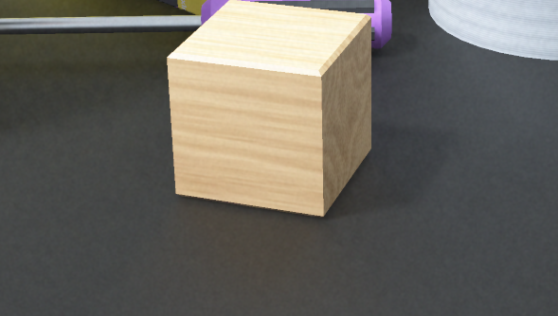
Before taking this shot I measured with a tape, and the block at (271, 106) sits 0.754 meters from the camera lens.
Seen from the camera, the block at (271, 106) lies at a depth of 0.754 meters.
